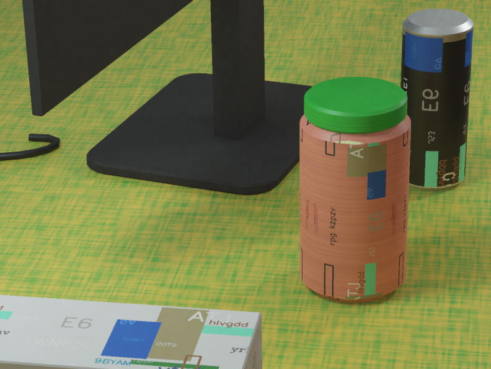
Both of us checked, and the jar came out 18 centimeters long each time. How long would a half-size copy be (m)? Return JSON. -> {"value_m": 0.09}
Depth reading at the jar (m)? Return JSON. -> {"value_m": 1.199}
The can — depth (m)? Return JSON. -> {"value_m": 1.38}
